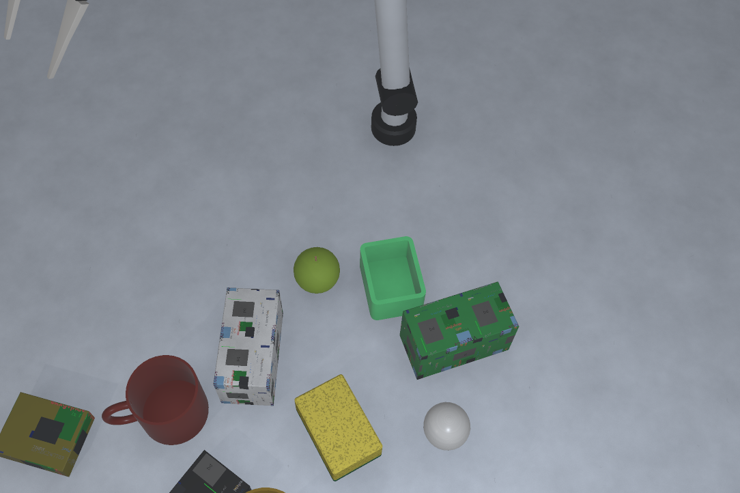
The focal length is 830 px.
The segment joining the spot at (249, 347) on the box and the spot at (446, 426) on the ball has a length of 10 inches.
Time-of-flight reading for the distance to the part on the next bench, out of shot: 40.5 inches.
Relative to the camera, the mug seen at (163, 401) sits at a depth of 41.1 inches.
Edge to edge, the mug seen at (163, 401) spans 4.1 inches.
